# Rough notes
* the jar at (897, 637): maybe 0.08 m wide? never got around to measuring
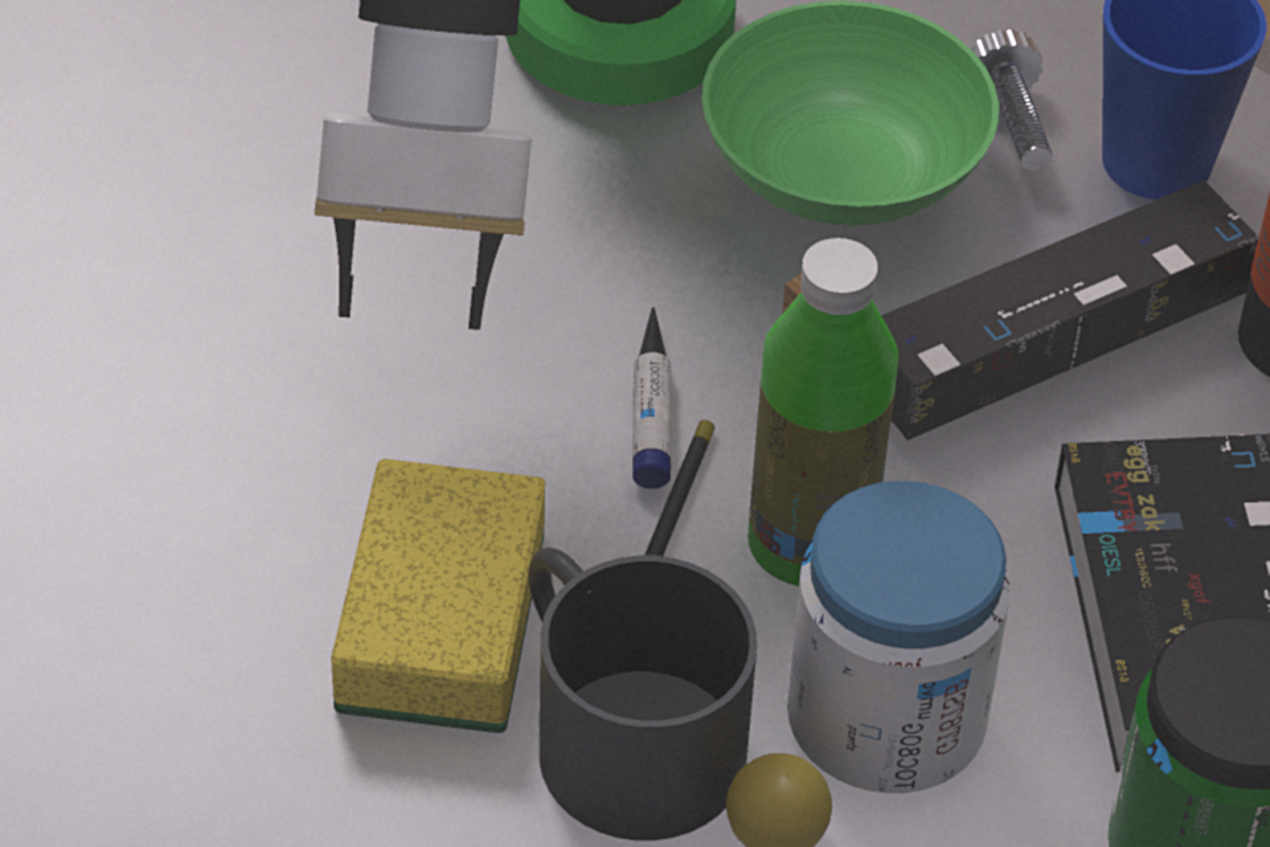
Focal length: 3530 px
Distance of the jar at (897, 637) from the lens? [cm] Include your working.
Actual size ~ 8.2 cm
Edges: (795, 624), (1000, 649)
Size in pixels = sqrt((1000 - 795)**2 + (649 - 624)**2) = 207 px
Depth = focal length * actual size / size in pixels = 3530 * 8.2 / 207 = 139.8 cm
